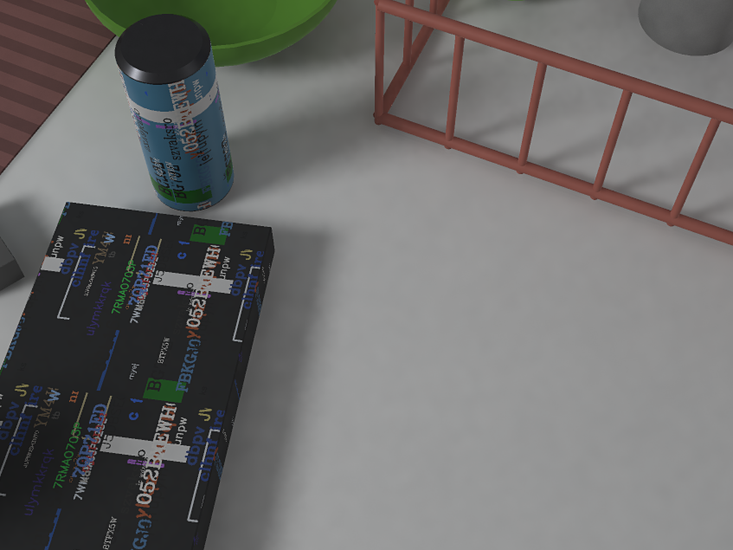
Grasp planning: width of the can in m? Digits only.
0.051
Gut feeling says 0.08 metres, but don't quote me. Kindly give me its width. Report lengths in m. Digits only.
0.051
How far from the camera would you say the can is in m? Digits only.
0.577
